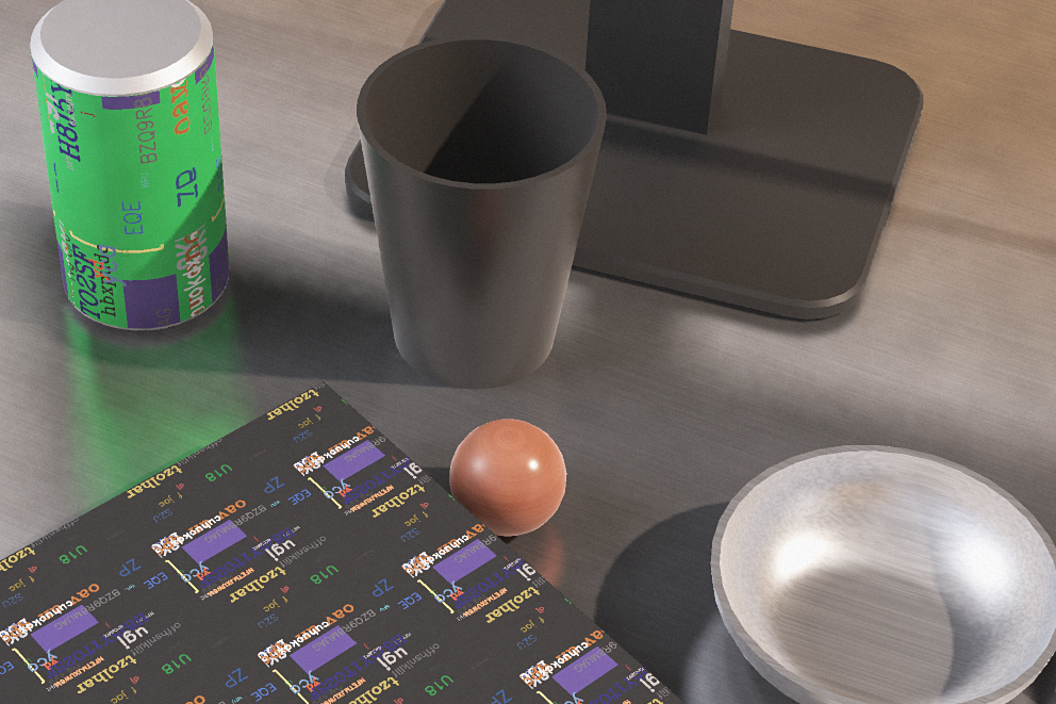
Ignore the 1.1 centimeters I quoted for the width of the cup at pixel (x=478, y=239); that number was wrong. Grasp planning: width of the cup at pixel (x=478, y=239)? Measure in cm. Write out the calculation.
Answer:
Depth ≈ 82.1 cm
Edge pixels: (368, 184), (578, 234)
Apparent size = √((578 − 368)² + (234 − 184)²) = 216 px
Focal length ≈ 2280 px
True size = depth × apparent size ÷ focal length = 82.1 × 216 ÷ 2280 = 7.8 cm
